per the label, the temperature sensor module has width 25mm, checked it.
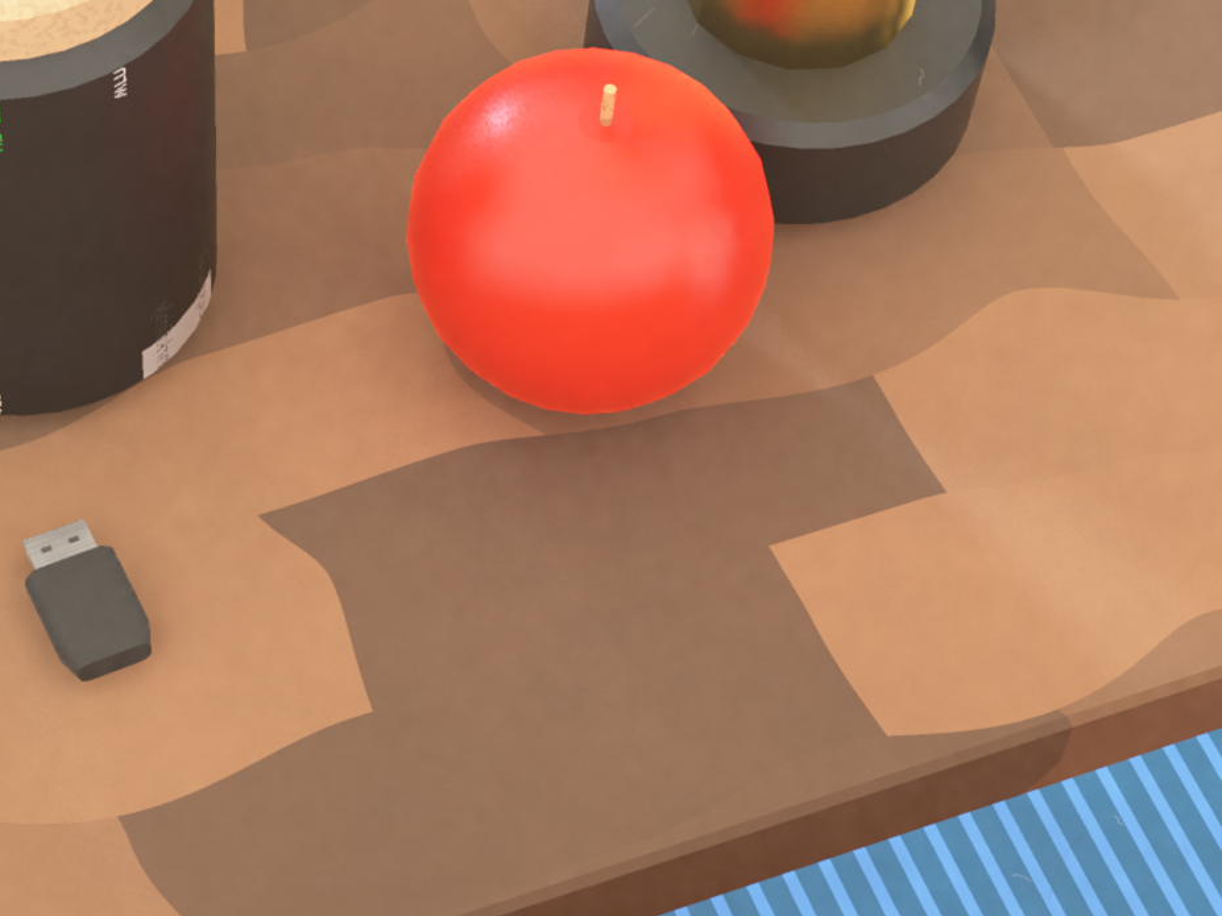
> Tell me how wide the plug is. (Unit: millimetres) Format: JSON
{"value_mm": 21}
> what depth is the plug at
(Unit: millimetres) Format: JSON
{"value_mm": 680}
